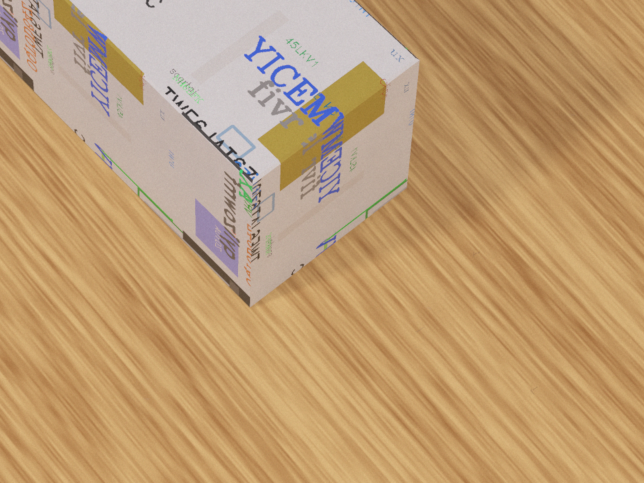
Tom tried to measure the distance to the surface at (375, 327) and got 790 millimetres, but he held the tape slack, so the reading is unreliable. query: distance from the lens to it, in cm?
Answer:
93 centimetres
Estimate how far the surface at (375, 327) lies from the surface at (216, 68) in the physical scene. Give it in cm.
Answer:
9.4 centimetres
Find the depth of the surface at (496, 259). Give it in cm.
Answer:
94.2 centimetres
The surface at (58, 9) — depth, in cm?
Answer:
90.8 centimetres
